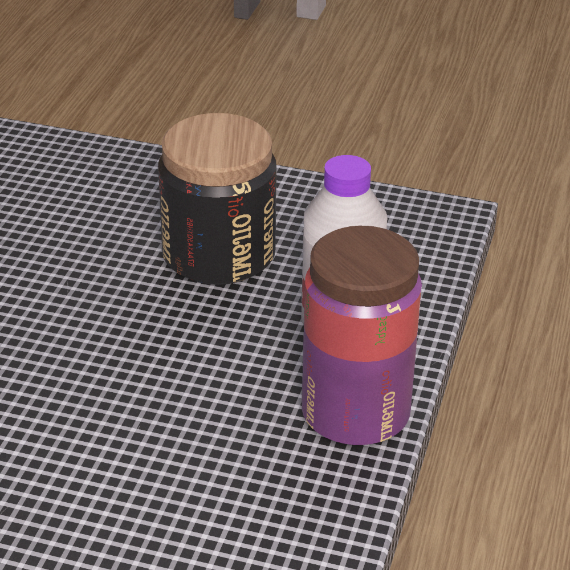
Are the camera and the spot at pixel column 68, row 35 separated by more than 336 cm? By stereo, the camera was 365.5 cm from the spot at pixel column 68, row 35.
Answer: yes
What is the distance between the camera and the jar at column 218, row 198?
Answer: approx. 119.1 cm
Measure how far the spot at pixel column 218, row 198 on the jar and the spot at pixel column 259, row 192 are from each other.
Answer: approx. 3.7 cm
